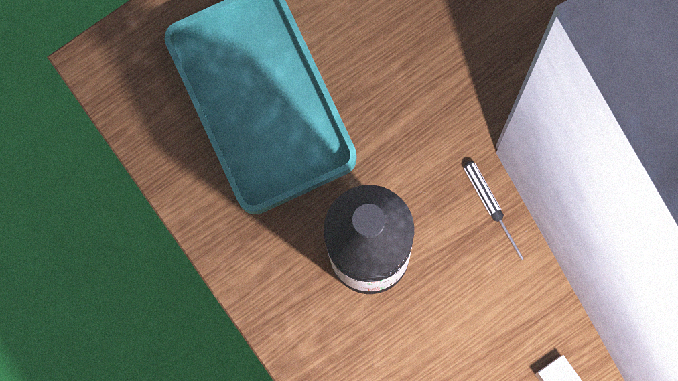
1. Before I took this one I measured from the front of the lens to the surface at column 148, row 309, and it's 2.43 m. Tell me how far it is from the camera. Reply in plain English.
The depth is 2.43 m.
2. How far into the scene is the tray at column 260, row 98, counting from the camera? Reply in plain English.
The depth is 1.67 m.
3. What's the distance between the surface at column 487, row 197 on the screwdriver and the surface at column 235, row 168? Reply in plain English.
0.26 m
